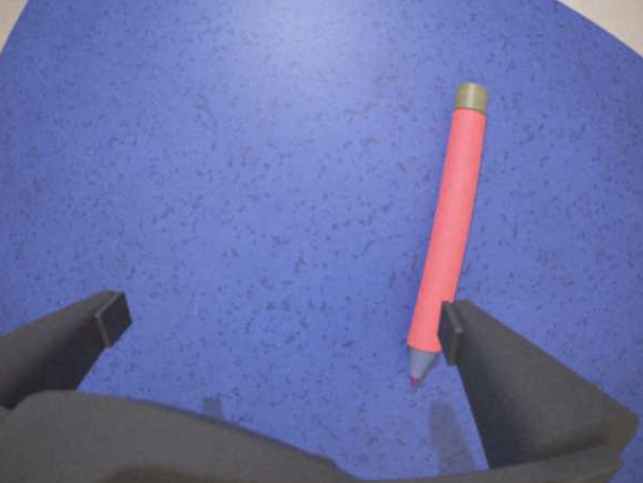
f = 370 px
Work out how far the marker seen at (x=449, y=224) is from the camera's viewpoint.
about 14.4 centimetres
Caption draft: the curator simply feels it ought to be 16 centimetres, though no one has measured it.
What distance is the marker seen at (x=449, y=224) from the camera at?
about 14.4 centimetres
